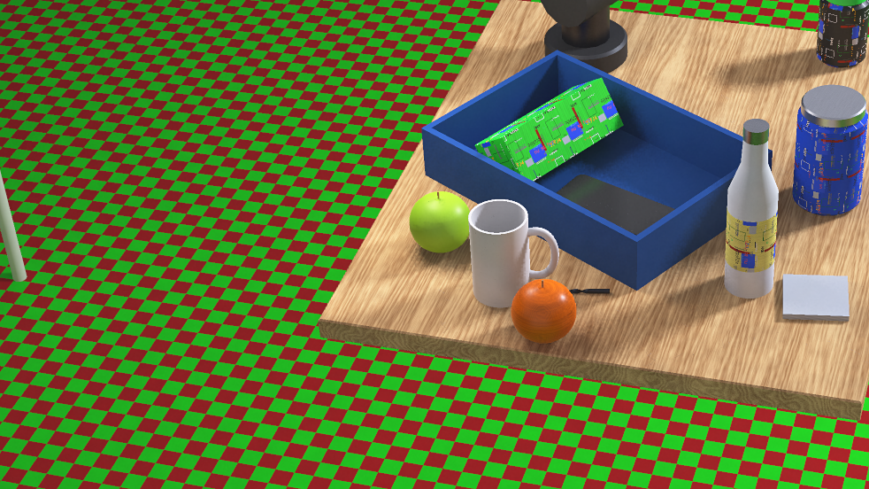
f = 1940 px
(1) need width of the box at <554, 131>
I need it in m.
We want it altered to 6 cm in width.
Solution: 0.08 m
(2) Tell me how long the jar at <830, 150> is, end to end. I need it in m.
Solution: 0.17 m
